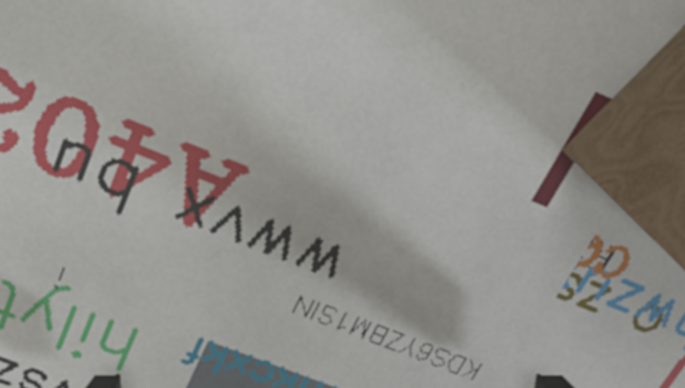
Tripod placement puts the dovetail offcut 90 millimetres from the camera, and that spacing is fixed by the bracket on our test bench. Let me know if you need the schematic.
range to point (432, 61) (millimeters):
138
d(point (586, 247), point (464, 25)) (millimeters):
44
